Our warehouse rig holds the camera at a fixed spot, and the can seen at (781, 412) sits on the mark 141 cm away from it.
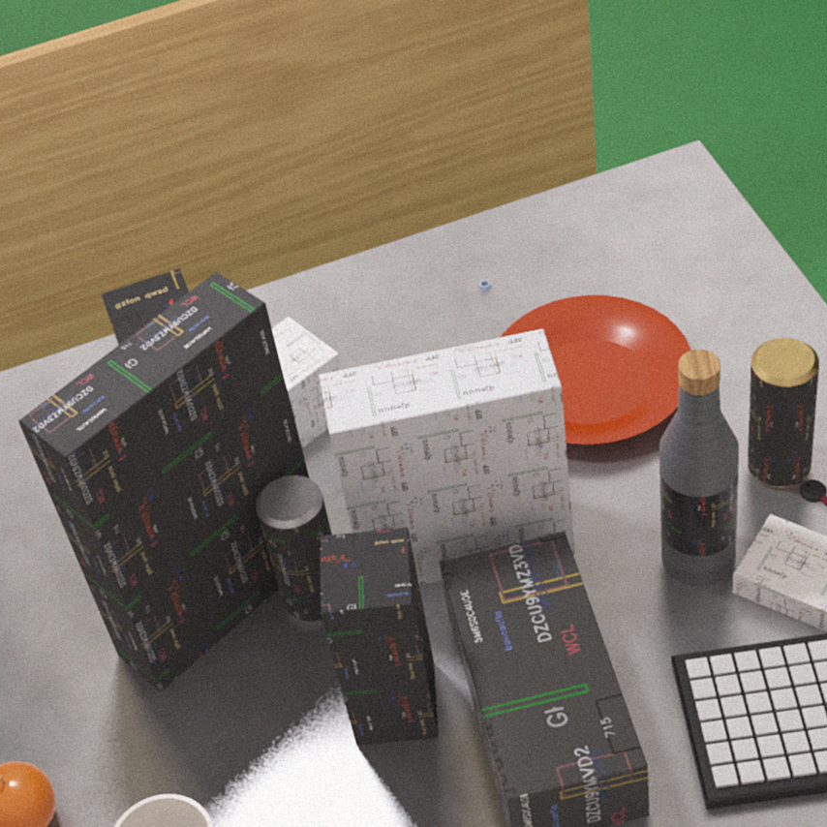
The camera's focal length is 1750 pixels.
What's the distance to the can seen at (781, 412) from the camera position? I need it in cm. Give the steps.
Distance = 141.0 cm (given)
Answer: 141.0 cm
